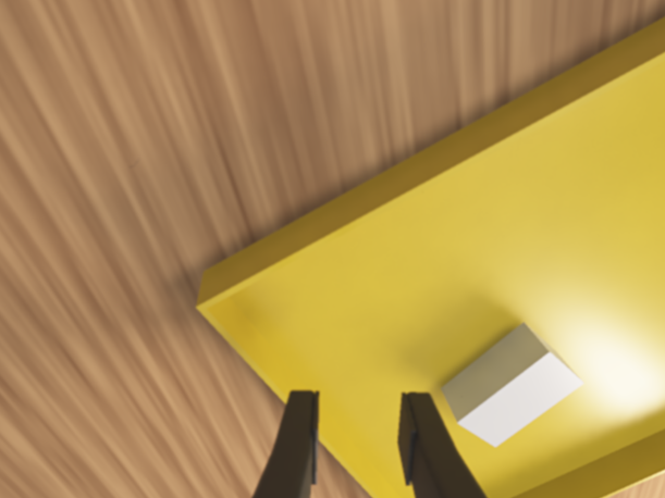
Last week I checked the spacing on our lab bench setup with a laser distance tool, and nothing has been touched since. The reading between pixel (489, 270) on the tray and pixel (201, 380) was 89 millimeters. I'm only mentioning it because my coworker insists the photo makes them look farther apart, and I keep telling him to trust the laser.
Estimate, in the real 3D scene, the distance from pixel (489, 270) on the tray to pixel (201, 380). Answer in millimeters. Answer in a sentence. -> It's 89 millimeters.
